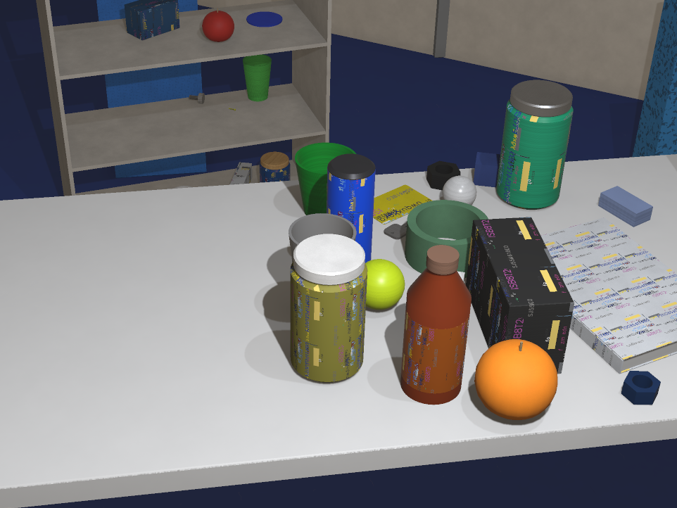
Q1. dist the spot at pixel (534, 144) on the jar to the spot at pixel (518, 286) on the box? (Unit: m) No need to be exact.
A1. around 0.29 meters

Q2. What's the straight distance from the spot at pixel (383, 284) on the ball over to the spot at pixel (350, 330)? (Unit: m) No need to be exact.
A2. around 0.12 meters

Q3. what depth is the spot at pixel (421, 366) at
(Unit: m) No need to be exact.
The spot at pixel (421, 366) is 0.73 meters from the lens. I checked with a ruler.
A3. 0.73 meters

